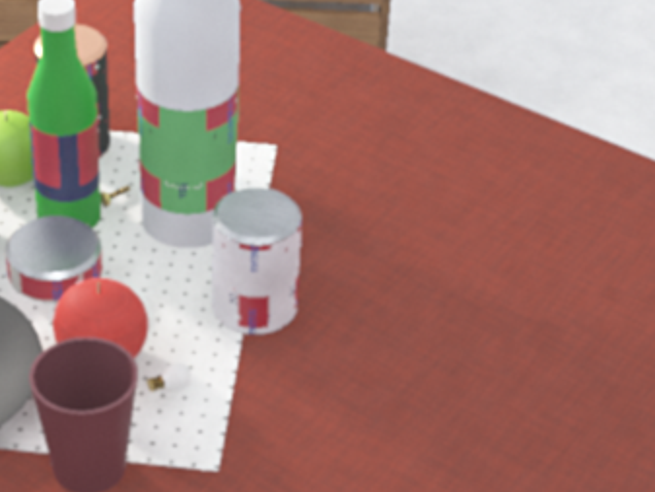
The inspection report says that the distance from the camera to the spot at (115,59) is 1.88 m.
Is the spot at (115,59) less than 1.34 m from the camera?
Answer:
No.
